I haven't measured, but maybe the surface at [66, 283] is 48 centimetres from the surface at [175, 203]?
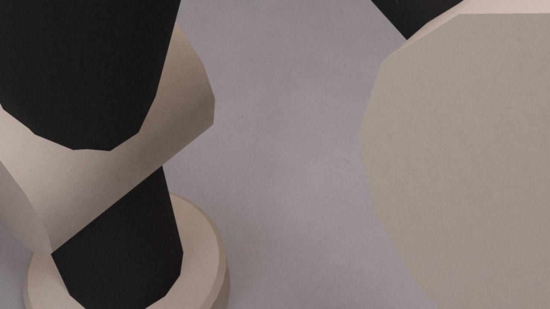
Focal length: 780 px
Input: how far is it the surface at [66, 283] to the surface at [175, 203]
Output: It's about 9.1 centimetres.
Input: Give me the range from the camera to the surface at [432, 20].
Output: The depth is 13.7 centimetres.
